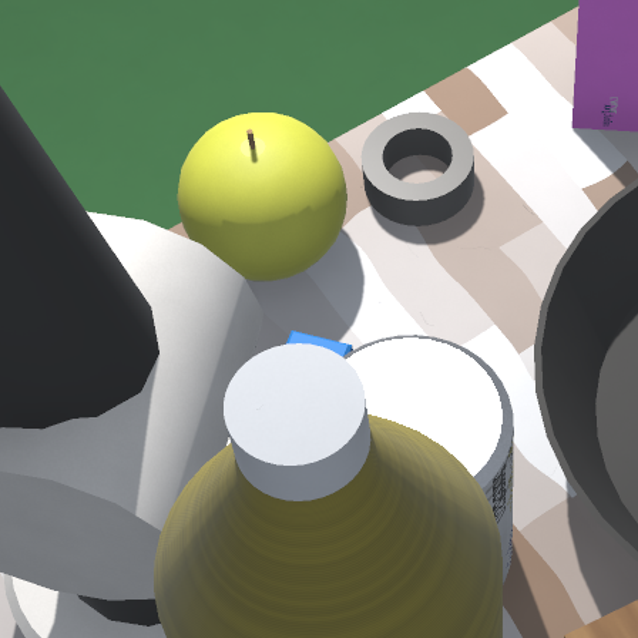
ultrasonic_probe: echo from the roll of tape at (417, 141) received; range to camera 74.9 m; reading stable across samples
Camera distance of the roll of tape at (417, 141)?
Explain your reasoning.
74.9 m can't be right, so I'll go by the picture.
Real size ≈ 5.0 cm
Opposite edges: (362, 169), (473, 169)
Apparent size = 473 - 362 = 111 px
Focal length ≈ 1650 px
Distance from the camera = focal length · real size / apparent size = 1650 · 5.0 / 111 = 74.3 cm
